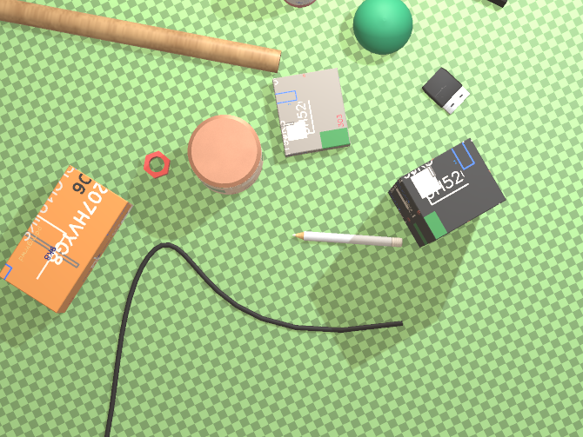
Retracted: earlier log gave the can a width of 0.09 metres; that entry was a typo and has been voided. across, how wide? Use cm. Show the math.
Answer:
Depth ~ 167.0 cm
Endpoints: (188, 154), (262, 154)
Size in pixels = 262 - 188 = 74 px
Focal length ~ 1670 px
Actual size = depth * size in pixels / focal length = 167.0 * 74 / 1670 = 7.4 cm
